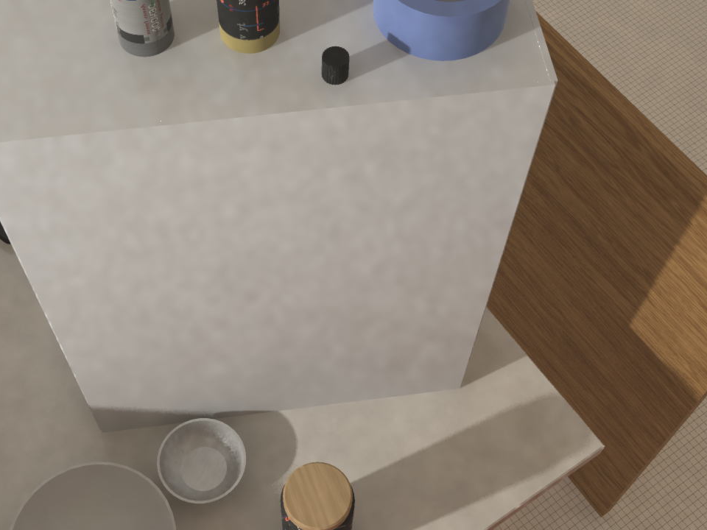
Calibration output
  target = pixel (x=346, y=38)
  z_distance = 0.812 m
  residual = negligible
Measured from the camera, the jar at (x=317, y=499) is 1.066 m away.
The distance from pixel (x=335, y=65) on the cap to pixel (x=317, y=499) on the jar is 0.485 m.
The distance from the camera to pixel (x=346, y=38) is 0.812 m.
